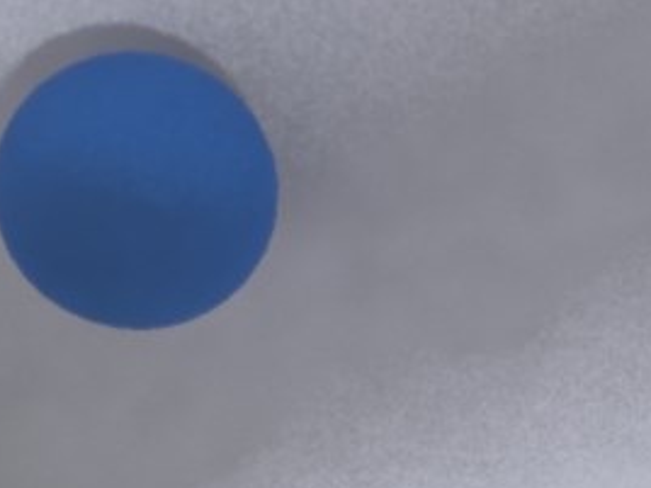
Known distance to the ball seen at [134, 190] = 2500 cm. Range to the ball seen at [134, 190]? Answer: Roughly 12.4 cm. The 2500 cm figure must have the wrong number or unit.
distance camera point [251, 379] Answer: I'd estimate 18.9 cm.
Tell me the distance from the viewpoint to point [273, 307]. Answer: Looks like 18 cm.
